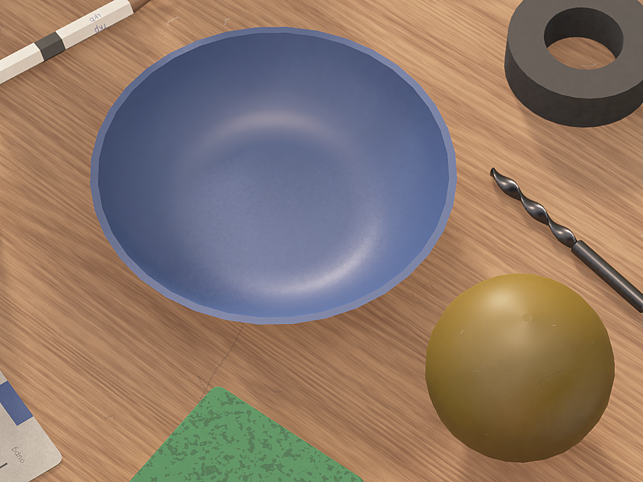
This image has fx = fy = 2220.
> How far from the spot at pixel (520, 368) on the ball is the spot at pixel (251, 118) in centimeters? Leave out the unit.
18.4
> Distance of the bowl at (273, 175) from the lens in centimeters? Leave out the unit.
86.6
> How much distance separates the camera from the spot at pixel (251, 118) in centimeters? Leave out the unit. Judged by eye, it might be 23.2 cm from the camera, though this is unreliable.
87.9
